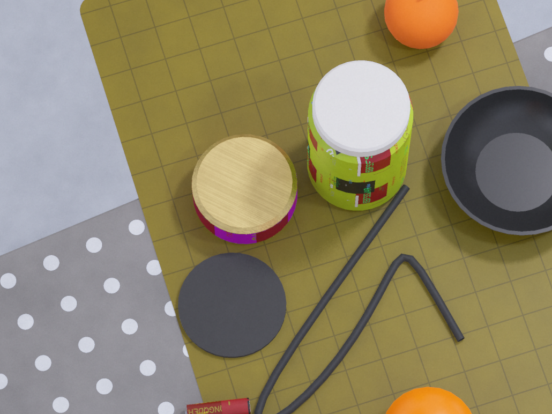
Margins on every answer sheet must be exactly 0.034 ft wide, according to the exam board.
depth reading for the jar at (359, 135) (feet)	6
